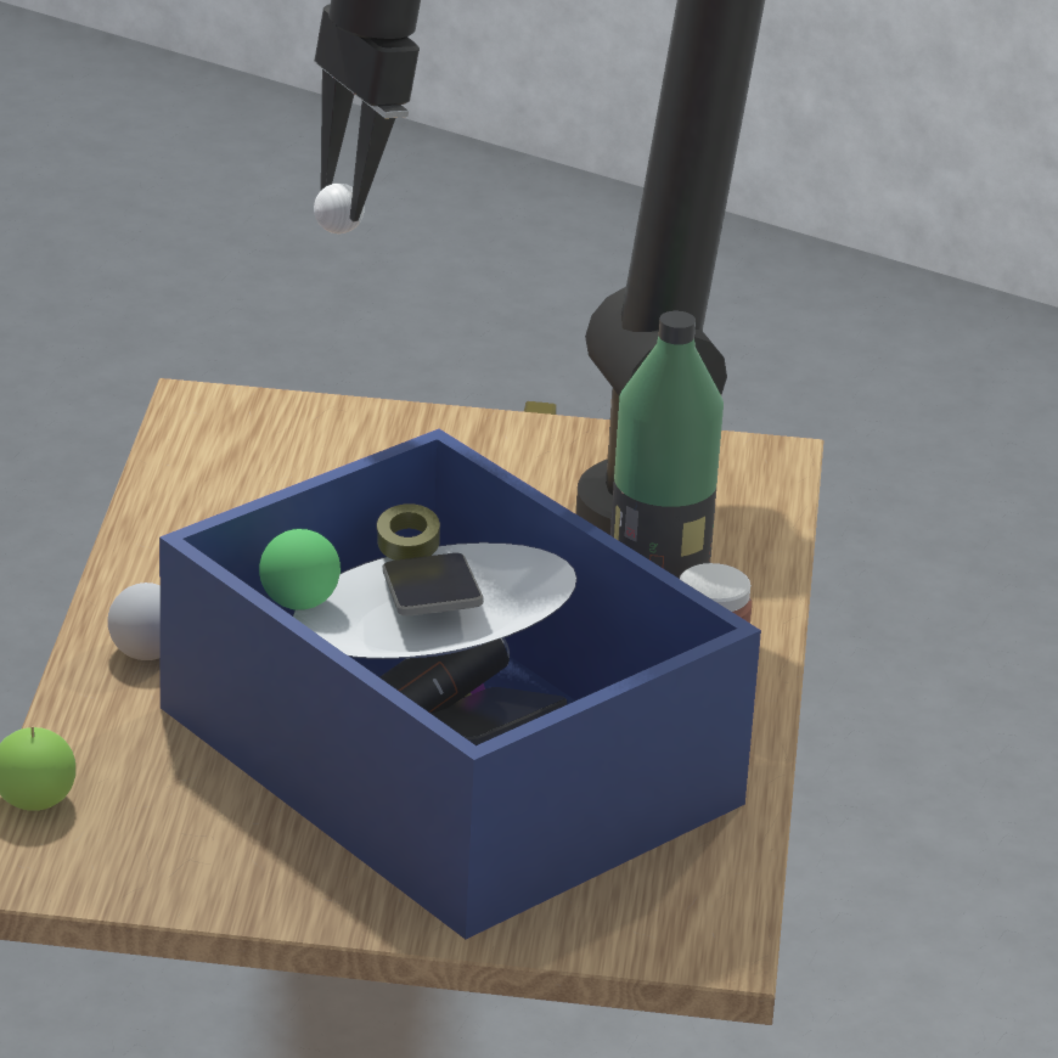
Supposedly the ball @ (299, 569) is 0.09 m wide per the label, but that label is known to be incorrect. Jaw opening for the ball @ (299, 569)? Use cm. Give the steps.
Distance: about 316.8 cm
Endpoints: (271, 597), (327, 541)
Span in pixels = sqrt((327 - 271)^2 + (597 - 541)^2) = 79 px
Focal length: about 3860 px
True span = distance * span in pixels / focal length = 316.8 * 79 / 3860 = 6.5 cm
